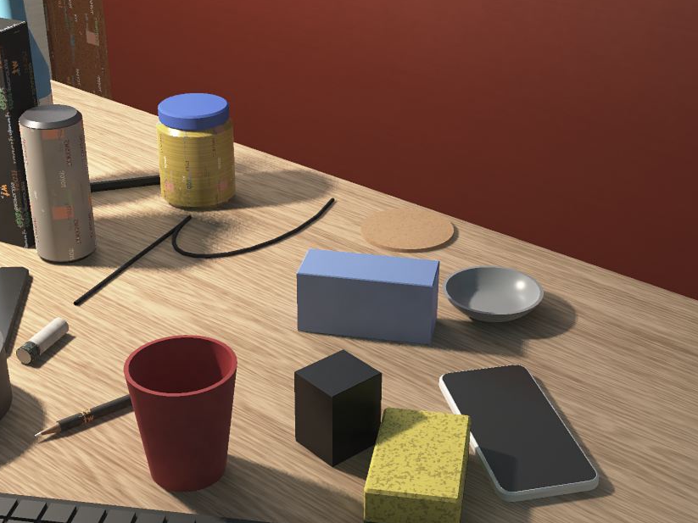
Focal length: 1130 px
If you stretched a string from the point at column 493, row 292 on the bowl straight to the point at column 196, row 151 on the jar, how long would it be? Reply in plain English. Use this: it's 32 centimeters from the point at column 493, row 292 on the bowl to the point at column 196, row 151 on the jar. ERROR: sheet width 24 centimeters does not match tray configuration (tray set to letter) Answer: It comes to 32 centimeters.
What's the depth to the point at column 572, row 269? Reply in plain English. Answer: The depth is 100.3 centimeters.
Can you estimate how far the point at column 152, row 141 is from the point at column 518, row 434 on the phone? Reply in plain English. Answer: I get 64.9 centimeters.
